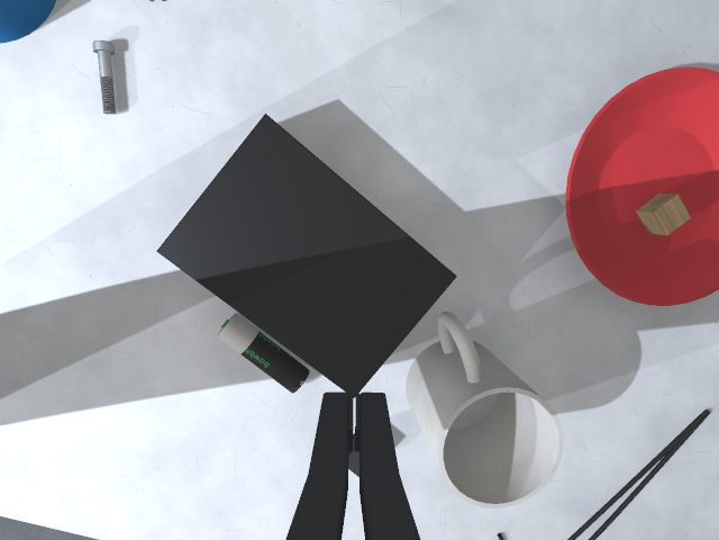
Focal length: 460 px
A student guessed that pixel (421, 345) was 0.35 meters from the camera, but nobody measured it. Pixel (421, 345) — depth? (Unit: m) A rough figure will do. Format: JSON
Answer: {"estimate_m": 0.36}
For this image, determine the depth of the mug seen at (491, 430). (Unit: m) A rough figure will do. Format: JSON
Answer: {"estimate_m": 0.36}
